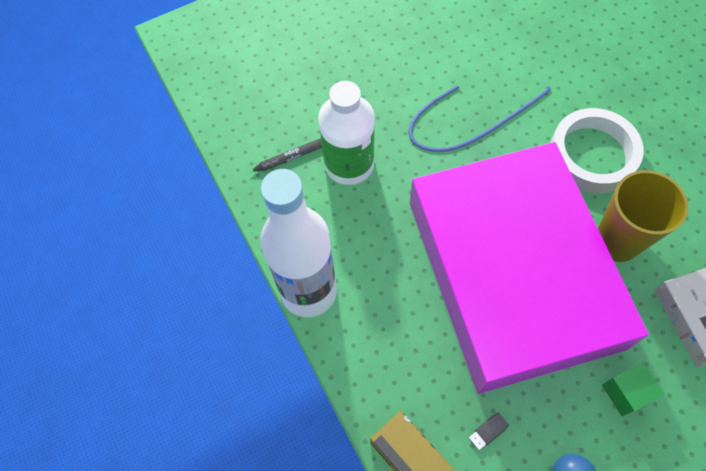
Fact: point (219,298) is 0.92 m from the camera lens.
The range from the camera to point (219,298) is 0.92 m.
